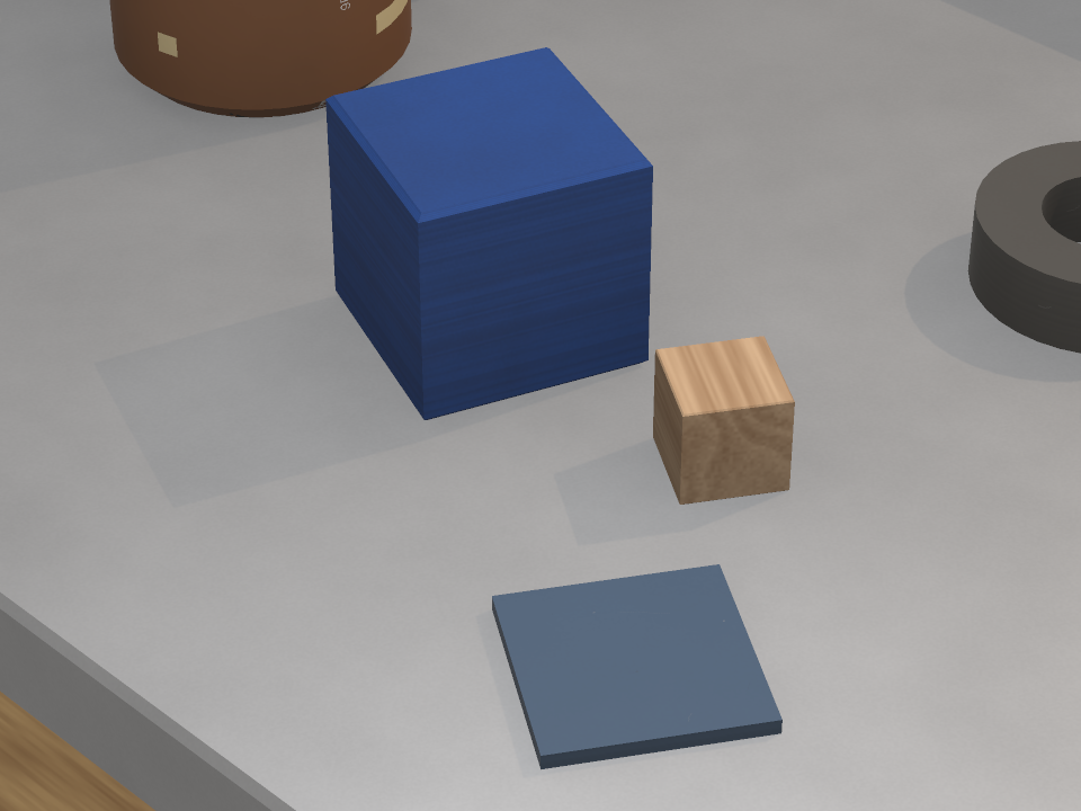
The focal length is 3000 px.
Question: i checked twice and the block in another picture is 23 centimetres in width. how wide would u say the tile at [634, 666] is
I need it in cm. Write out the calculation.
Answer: Depth ≈ 60.1 cm
Endpoints: (514, 683), (753, 647)
Apparent size = √((753 - 514)² + (683 - 647)²) = 242 px
True size = depth · apparent size / focal length = 60.1 · 242 / 3000 = 4.8 cm
